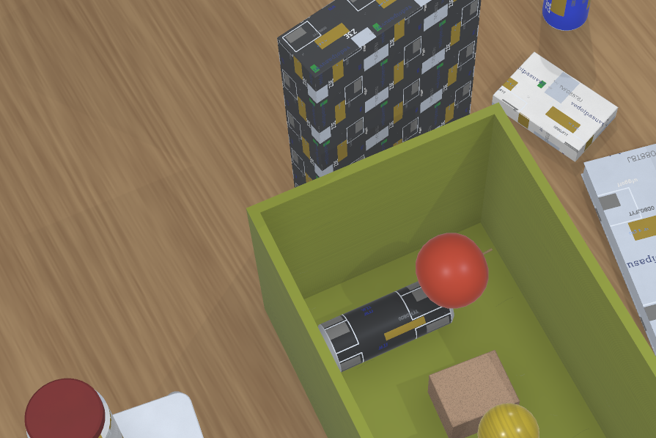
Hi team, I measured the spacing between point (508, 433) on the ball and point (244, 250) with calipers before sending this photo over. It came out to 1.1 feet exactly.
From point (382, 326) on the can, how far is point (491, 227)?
0.5 feet

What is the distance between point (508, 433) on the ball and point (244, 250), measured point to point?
1.1 feet

